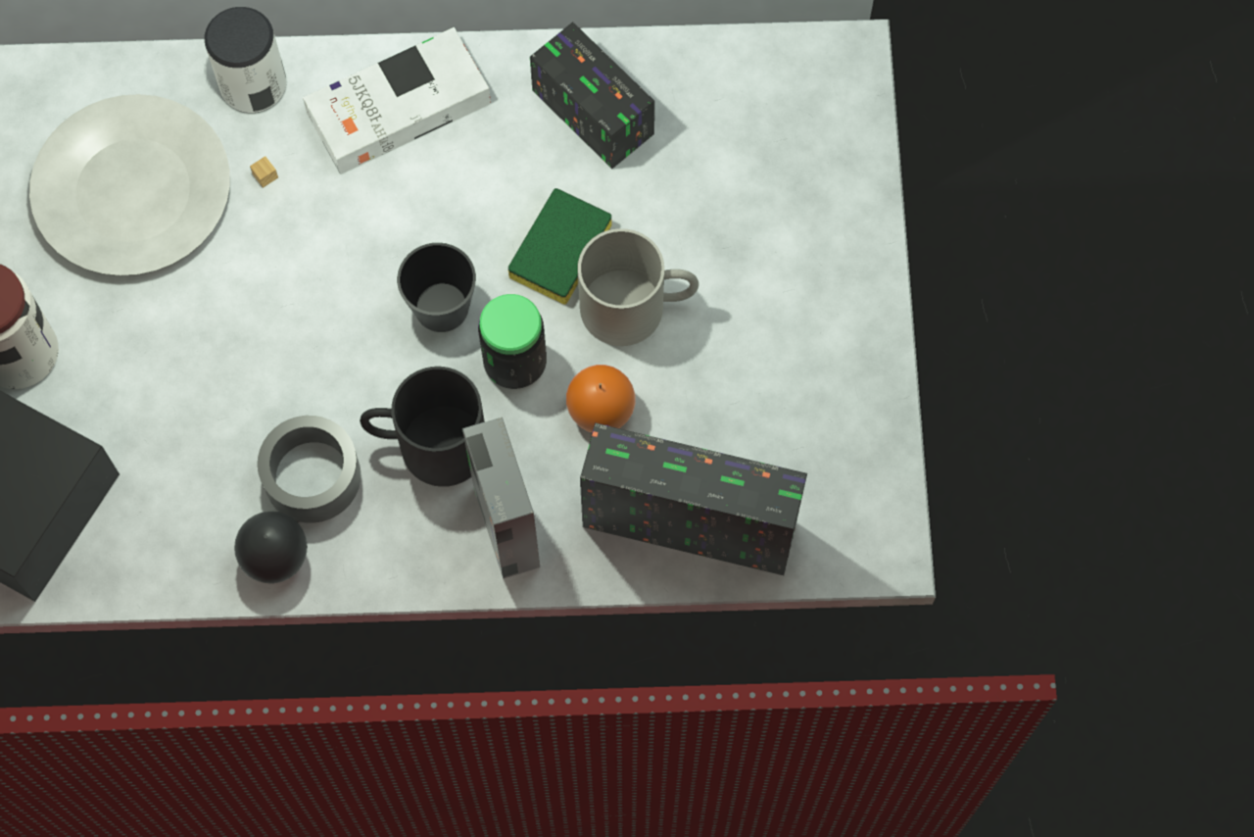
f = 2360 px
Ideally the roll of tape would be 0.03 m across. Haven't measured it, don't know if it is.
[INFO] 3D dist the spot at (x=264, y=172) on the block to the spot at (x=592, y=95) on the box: 0.37 m
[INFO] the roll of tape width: 0.1 m
